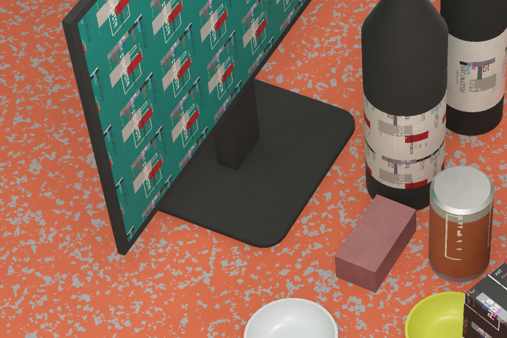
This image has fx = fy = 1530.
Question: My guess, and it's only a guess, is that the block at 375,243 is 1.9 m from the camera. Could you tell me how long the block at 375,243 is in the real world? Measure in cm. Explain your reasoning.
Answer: Distance from the camera ≈ 164.5 cm
Opposite edges: (350, 282), (401, 203)
Apparent size = √((401 − 350)² + (282 − 203)²) = 94 px
True size = distance from the camera × apparent size ÷ focal length = 164.5 × 94 ÷ 1530 = 10.1 cm
